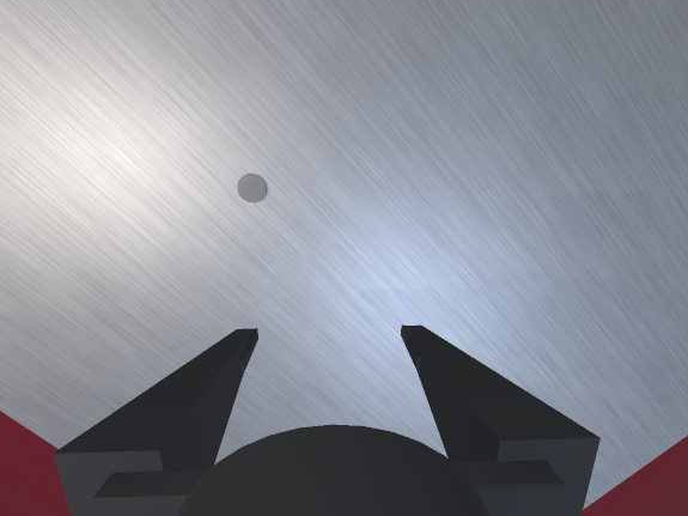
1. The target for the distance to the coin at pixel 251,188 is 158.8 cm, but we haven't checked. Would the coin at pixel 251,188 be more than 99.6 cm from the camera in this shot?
No
